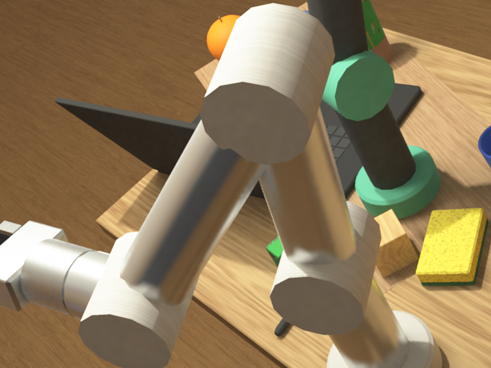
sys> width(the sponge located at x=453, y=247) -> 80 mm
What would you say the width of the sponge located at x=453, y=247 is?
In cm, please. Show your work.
True size ~ 8.0 cm (from the question)
There's nothing to calculate: the width is 8.0 cm.
